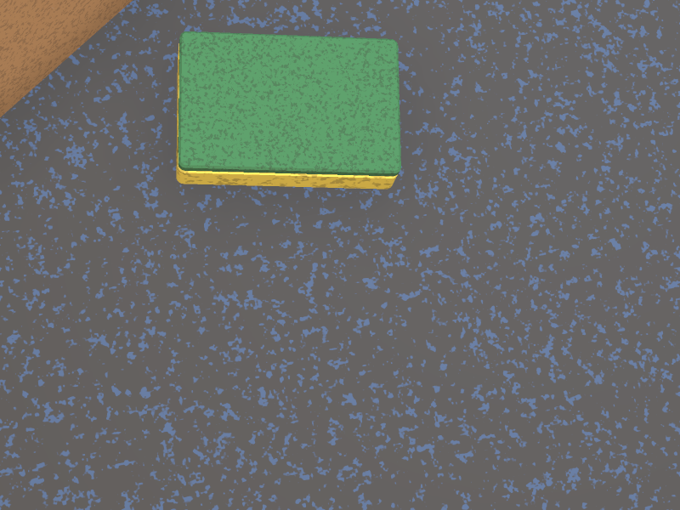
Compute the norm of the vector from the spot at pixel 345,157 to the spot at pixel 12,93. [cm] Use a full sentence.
The Euclidean distance from the spot at pixel 345,157 to the spot at pixel 12,93 measures 14.9cm.

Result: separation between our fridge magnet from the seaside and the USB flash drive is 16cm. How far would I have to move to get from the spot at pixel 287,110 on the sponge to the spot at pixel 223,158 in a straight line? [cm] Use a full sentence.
Measured in 3D, the distance from the spot at pixel 287,110 on the sponge to the spot at pixel 223,158 is 3.6cm.

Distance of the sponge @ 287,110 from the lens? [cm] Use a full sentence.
The depth of the sponge @ 287,110 is 75.2cm.

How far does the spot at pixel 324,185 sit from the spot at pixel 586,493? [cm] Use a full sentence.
The 3D distance between the spot at pixel 586,493 and the spot at pixel 324,185 comes to 18cm.

